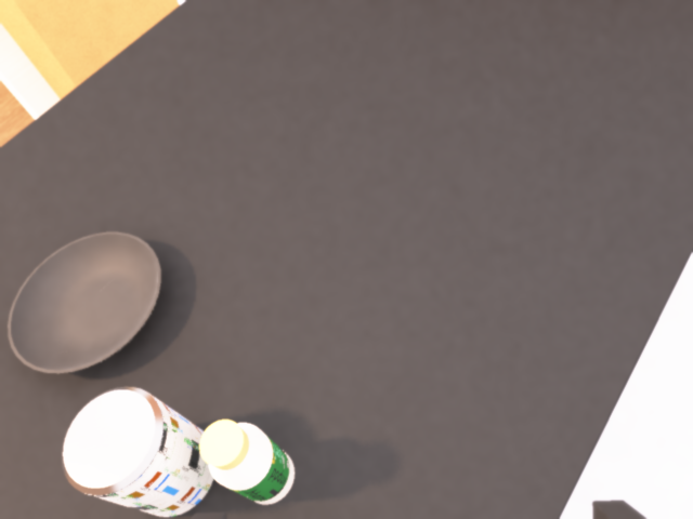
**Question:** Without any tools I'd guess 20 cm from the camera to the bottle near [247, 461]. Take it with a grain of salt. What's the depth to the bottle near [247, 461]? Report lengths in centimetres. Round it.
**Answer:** 36 cm

